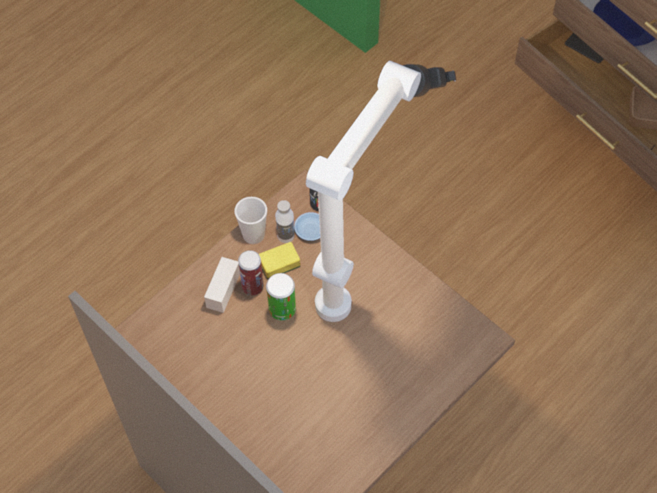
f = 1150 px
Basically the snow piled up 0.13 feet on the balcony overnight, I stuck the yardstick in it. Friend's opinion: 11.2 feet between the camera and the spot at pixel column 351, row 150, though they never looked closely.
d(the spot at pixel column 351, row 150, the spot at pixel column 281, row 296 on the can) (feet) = 1.6
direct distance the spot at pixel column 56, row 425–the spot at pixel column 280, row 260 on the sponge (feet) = 3.7
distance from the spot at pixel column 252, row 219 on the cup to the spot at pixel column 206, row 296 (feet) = 0.8
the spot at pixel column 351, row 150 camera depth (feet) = 7.6
